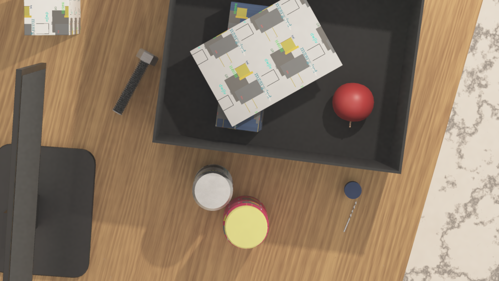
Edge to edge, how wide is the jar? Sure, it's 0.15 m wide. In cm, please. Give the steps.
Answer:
True size = 15.0 cm (your figure)
No estimate is needed, so the answer is 15.0 cm.
